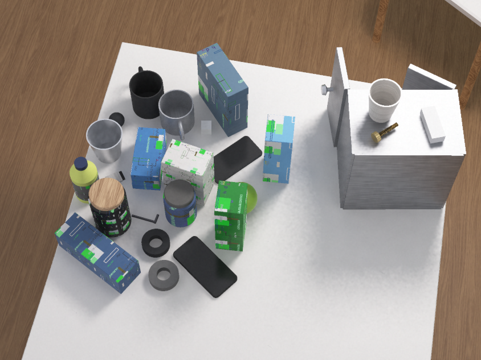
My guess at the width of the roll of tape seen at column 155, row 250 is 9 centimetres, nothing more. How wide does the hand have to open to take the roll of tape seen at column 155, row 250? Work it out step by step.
Distance from the camera ~ 226.3 cm
Edges: (141, 243), (170, 243)
Size in the image = 170 - 141 = 29 px
Focal length ~ 970 px
Real size = distance from the camera * size in the image / focal length = 226.3 * 29 / 970 = 6.8 cm
